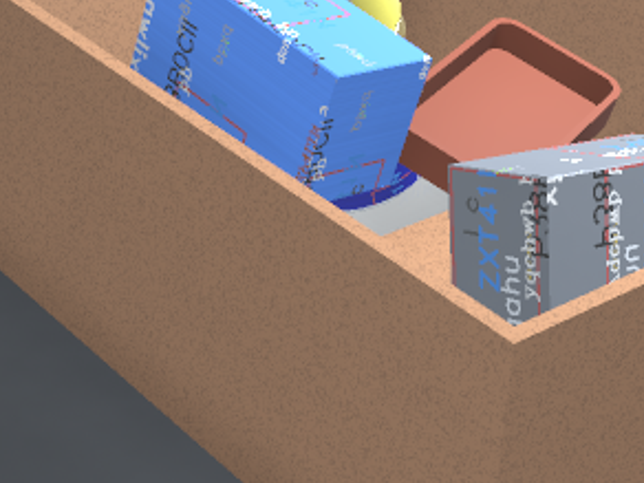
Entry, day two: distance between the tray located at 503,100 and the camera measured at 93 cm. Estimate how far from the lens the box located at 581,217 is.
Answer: ~79.2 cm
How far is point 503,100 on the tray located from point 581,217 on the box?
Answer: ~15.2 cm
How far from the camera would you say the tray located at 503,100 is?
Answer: 93 cm
